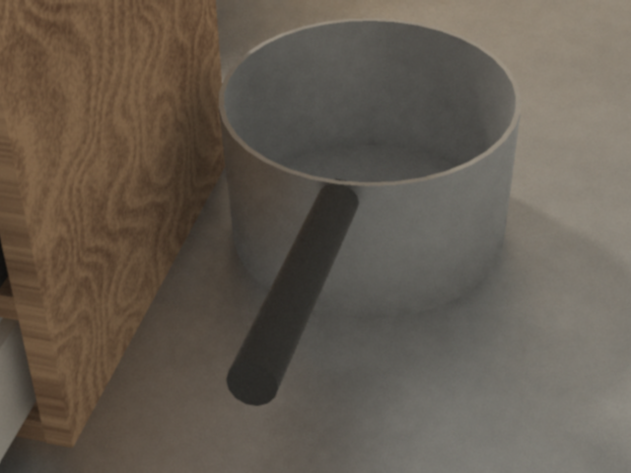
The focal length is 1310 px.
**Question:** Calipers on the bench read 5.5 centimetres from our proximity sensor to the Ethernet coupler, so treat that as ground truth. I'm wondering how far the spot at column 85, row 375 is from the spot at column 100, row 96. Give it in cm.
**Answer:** around 14.3 centimetres

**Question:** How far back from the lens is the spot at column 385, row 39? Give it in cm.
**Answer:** around 80.8 centimetres

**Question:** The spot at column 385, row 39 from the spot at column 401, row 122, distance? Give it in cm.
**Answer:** around 6 centimetres

